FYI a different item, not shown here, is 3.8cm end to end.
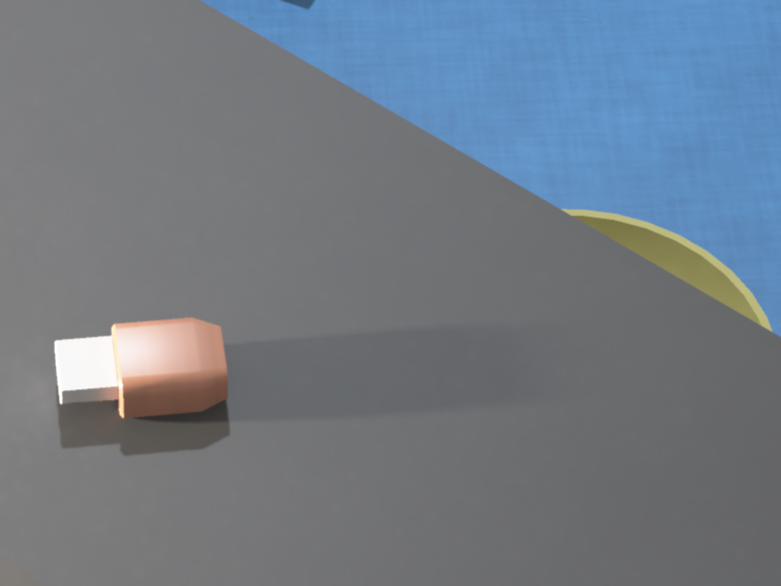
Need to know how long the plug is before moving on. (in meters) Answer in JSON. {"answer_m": 0.036}
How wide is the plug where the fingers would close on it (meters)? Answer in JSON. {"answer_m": 0.021}
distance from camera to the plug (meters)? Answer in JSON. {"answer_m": 0.684}
